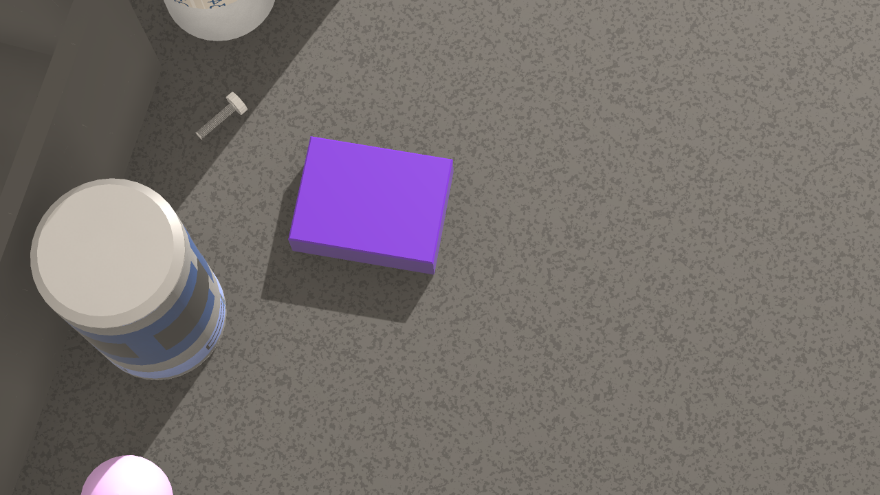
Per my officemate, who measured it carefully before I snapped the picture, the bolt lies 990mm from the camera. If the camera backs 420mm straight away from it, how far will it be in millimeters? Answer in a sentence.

Going by the figure you gave, it's 1410mm.

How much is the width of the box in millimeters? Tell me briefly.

92mm wide.

